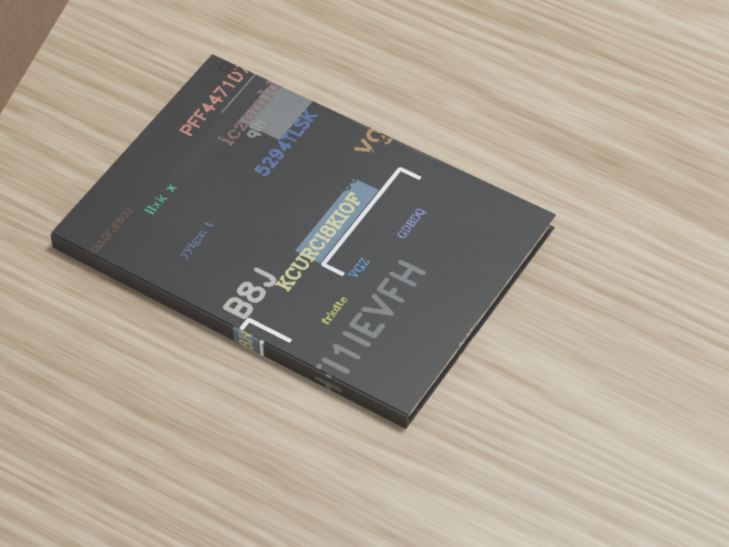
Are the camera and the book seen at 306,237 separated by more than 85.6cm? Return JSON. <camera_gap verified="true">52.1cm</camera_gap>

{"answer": false}

